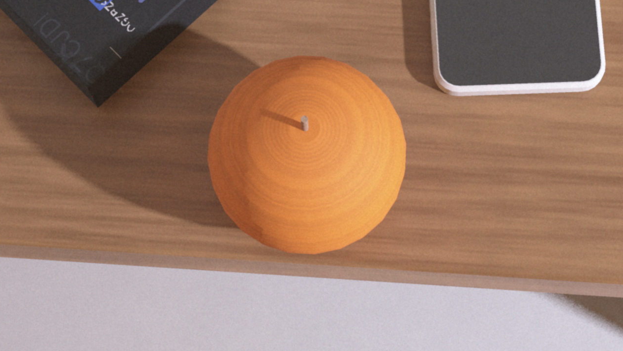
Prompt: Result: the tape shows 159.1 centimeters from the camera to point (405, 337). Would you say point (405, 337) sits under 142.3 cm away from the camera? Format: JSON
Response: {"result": false}

